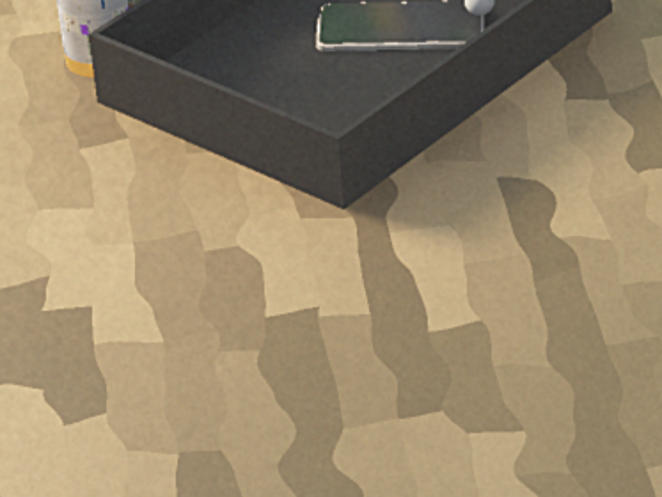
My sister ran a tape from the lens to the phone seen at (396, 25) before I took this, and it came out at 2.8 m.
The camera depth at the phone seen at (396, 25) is 2.8 m.
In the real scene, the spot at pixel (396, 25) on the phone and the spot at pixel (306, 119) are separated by 0.16 m, point to point.
